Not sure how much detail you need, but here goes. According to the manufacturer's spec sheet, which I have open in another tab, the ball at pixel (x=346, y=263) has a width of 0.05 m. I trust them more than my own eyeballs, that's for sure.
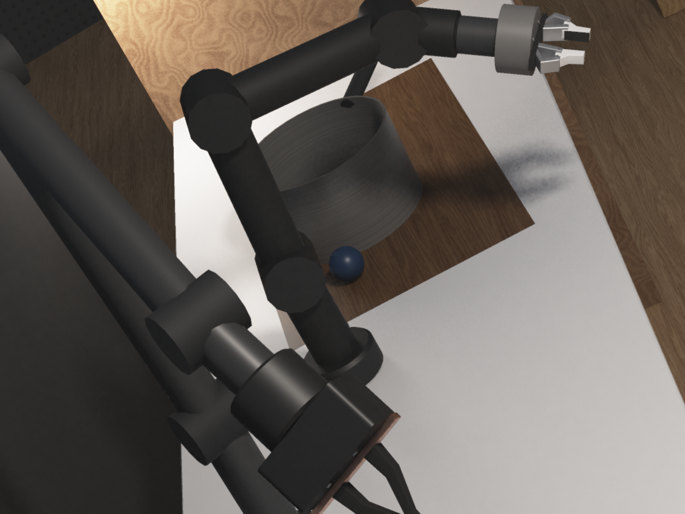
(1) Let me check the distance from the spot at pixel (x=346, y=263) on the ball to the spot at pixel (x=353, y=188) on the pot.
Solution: 0.12 m
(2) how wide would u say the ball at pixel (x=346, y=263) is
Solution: 0.05 m
